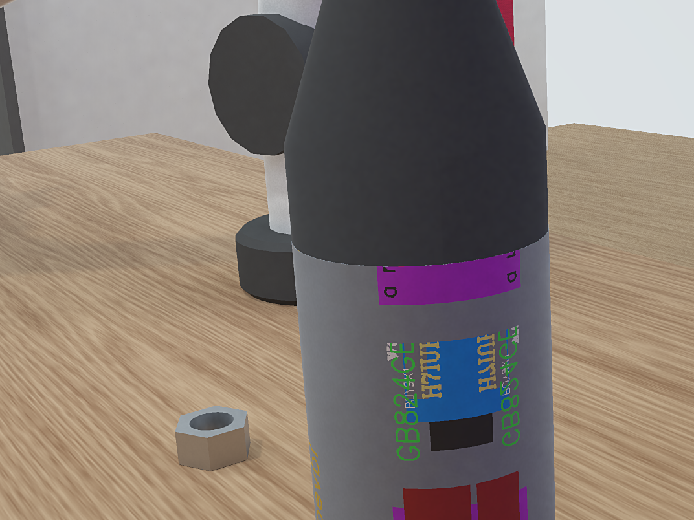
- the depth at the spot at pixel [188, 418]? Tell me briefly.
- It's 0.415 m away.
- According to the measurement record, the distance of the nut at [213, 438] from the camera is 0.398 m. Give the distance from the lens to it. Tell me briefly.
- The camera is 0.398 m from the nut at [213, 438].
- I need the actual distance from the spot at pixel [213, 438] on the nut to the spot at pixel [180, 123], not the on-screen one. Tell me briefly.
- 3.831 m
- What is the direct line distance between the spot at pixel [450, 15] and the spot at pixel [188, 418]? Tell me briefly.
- Straight line: 0.235 m.
